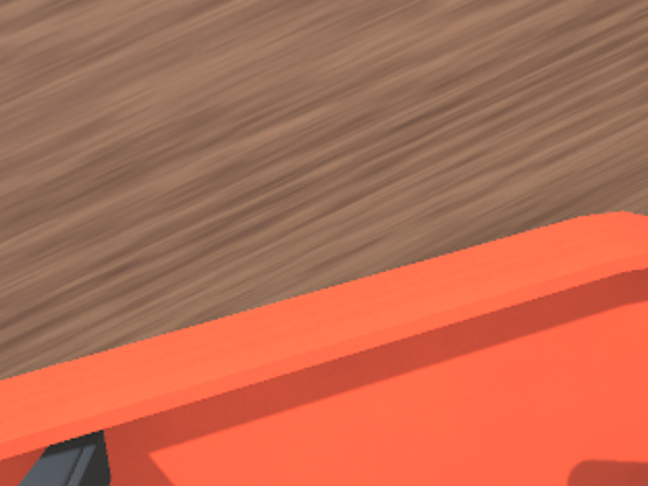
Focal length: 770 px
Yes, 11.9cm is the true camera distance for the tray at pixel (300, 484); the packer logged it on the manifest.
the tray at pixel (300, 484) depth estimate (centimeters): 11.9
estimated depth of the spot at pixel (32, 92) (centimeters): 8.3
